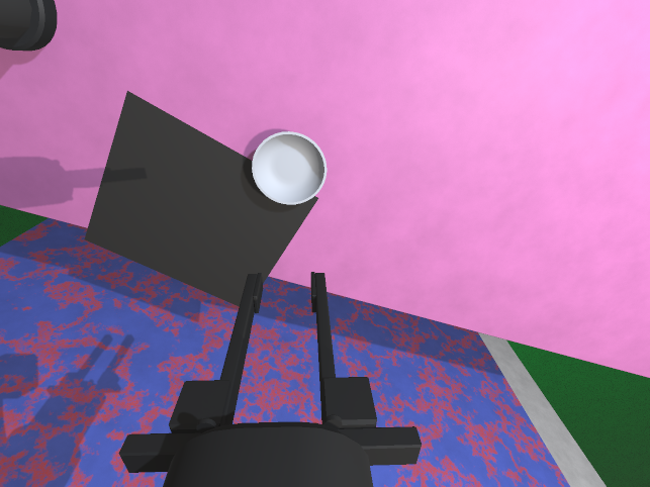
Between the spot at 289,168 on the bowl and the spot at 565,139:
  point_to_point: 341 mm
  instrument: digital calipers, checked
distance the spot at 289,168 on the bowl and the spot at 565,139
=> 341 mm
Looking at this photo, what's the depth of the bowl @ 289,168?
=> 399 mm
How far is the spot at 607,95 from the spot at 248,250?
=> 481 mm
